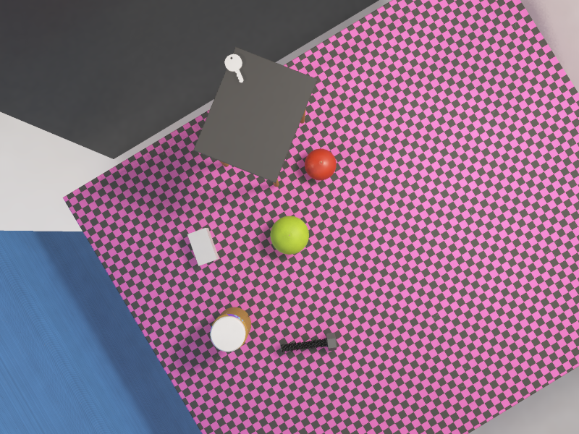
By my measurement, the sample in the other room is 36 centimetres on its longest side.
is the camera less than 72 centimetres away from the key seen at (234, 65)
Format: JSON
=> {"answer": false}
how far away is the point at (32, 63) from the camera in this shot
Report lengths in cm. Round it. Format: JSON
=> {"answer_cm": 101}
